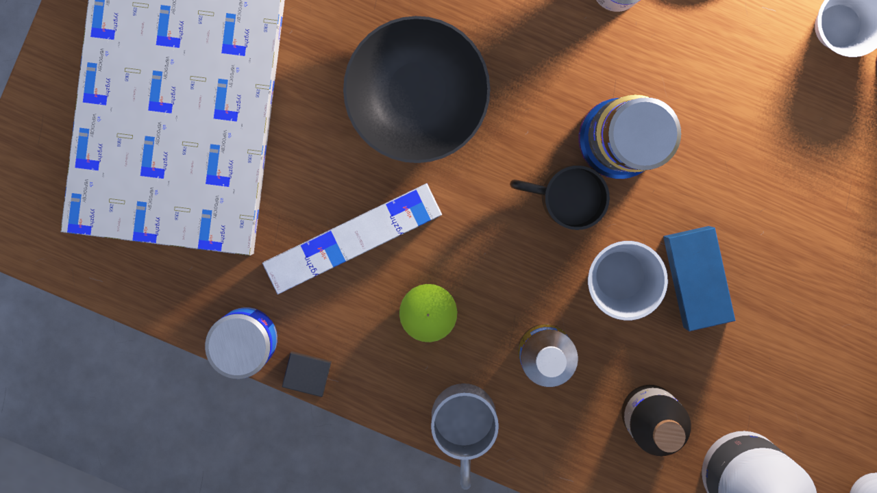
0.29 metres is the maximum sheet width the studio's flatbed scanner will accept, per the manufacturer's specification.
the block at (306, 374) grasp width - 0.04 metres.
